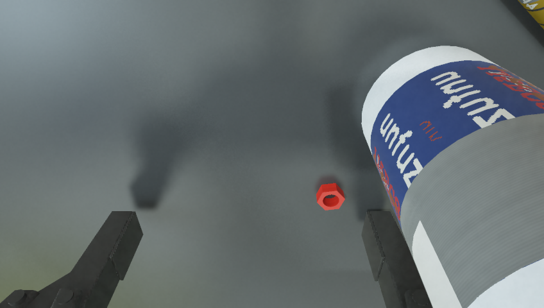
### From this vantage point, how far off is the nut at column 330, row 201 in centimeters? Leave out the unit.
13

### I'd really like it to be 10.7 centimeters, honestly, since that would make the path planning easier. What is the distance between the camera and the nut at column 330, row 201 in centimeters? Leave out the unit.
13

